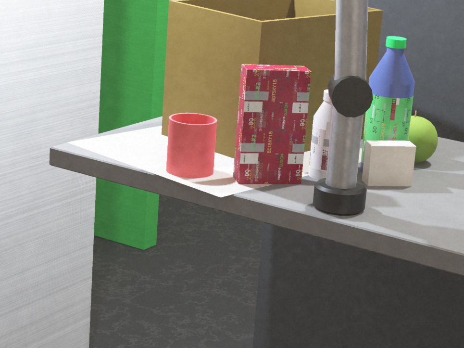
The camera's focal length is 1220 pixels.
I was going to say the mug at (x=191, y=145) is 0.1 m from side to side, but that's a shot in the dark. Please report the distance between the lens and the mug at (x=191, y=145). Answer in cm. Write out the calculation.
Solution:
True size ≈ 6.9 cm
Opposite edges: (167, 144), (215, 147)
Size in the image = sqrt((215 - 167)^2 + (147 - 144)^2) = 48 px
Distance = focal length * true size / size in the image = 1220 * 6.9 / 48 = 175.4 cm
